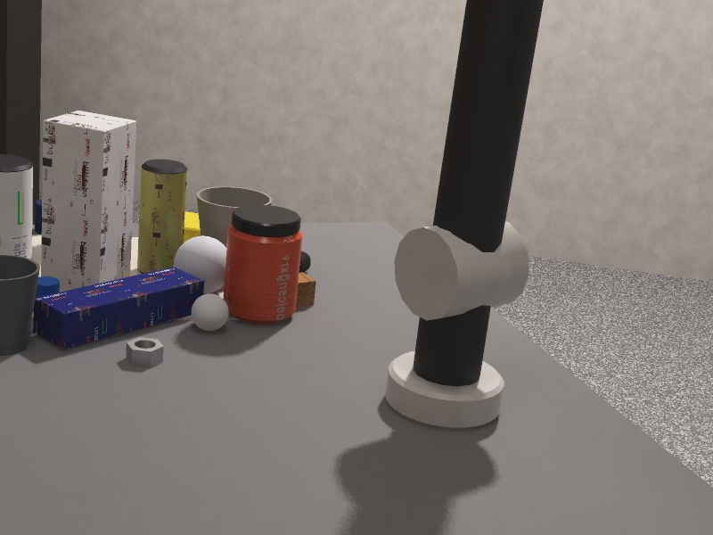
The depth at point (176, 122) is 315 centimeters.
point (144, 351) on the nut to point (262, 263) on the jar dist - 13 centimeters
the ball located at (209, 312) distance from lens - 85 centimeters
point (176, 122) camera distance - 315 centimeters
